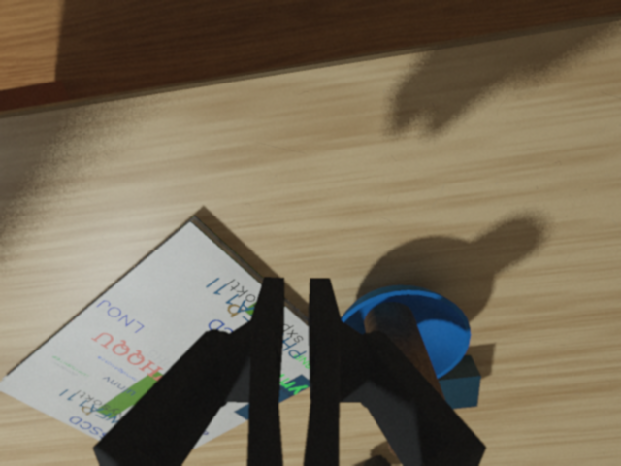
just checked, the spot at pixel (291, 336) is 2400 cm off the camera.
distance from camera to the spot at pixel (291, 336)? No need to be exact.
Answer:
2400 cm can't be right. It looks like about 25 cm.
